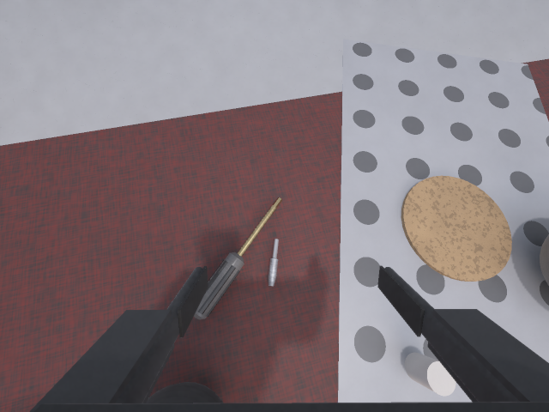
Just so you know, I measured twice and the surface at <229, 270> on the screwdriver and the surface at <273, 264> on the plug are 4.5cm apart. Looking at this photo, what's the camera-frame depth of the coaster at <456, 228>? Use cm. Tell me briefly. 27.3cm from the camera.
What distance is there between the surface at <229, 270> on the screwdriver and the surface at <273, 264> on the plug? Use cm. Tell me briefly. 4.5cm
